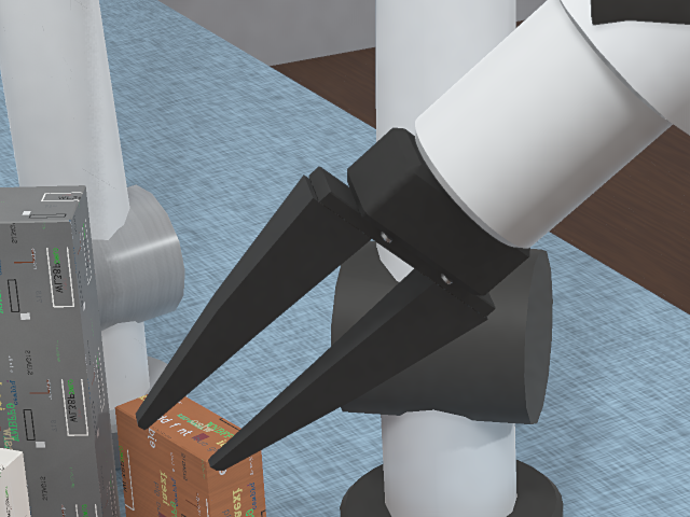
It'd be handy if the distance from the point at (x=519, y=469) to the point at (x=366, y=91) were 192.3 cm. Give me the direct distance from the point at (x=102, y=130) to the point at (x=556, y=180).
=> 74.7 cm
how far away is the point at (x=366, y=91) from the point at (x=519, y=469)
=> 312.5 cm
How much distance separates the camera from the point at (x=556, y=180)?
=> 79.7 cm
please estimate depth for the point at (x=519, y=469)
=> 146.1 cm
